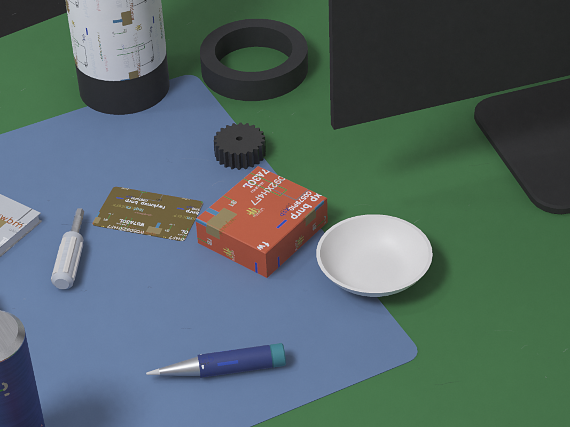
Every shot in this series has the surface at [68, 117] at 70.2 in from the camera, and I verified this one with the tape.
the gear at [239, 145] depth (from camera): 66.8 in
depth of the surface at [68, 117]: 70.2 in
